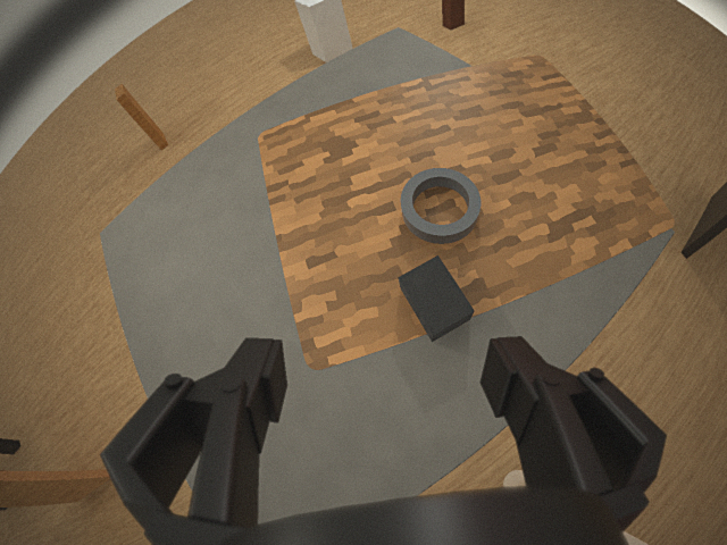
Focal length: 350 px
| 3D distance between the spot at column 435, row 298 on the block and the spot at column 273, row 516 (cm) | 34 |
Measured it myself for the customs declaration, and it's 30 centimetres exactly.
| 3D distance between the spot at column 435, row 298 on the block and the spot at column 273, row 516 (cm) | 30 |
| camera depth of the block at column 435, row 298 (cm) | 34 |
